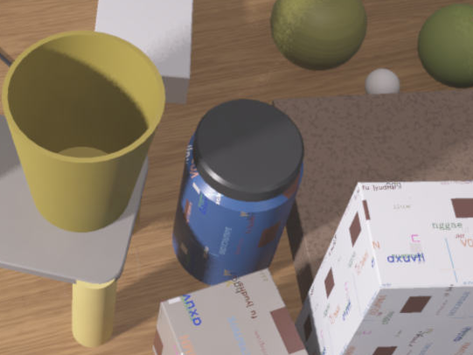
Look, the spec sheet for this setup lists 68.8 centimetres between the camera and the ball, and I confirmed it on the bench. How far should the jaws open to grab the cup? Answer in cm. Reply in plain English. The cup measures 7.4 centimetres across.
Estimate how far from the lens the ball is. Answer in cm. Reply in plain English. The distance from the camera to the ball is 68.8 centimetres.
